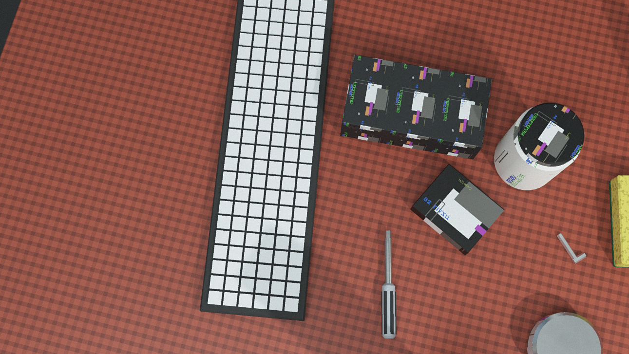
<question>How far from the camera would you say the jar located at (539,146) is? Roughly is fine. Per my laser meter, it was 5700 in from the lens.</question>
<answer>I think there's been a mix-up: it looks like 38 in, not 5700 in.</answer>
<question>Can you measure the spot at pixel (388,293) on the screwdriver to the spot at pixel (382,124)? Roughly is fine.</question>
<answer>My estimate is 8 in.</answer>
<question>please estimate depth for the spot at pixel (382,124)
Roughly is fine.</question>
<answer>Around 41 in.</answer>
